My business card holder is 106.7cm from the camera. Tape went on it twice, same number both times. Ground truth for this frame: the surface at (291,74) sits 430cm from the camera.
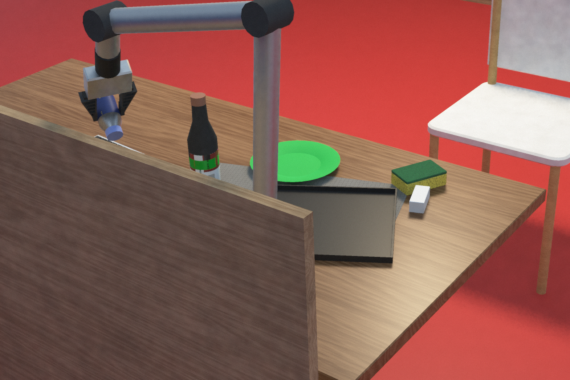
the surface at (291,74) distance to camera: 430cm
